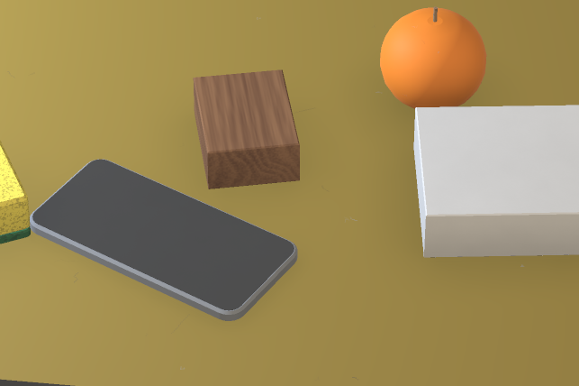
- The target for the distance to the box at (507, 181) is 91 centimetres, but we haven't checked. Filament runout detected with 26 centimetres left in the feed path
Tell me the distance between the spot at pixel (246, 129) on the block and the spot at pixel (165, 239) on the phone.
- 9 centimetres
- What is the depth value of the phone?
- 155 centimetres
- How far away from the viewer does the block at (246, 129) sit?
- 160 centimetres
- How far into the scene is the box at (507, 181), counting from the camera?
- 156 centimetres
